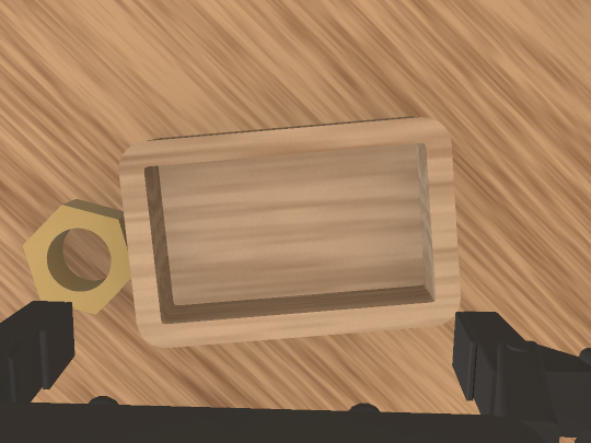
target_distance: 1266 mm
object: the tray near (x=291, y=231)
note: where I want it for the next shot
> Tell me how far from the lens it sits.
268 mm.
